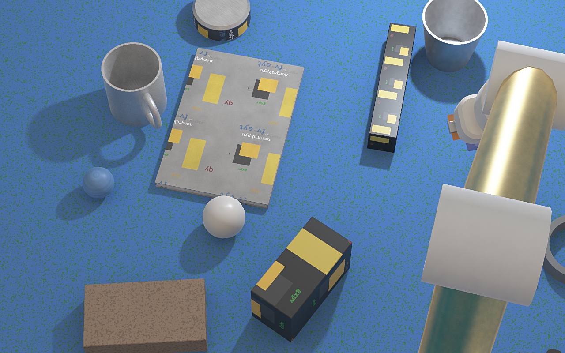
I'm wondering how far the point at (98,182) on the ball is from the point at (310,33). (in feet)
1.3 feet
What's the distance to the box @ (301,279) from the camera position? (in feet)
4.9 feet
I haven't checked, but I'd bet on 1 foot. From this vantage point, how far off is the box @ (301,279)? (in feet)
4.9 feet
